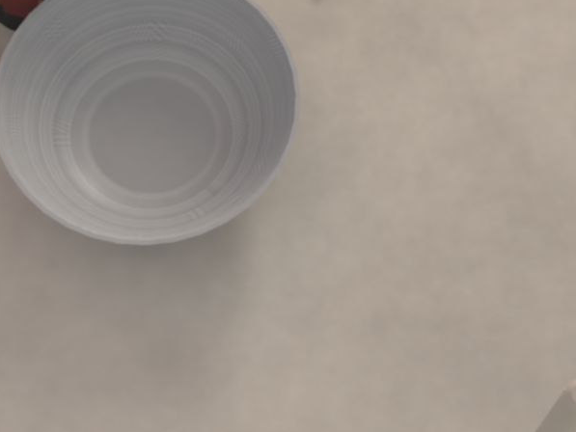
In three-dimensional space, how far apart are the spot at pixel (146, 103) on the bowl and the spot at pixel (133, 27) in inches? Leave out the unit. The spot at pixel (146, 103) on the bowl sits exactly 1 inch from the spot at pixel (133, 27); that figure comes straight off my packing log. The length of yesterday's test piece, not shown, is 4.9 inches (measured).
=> 1
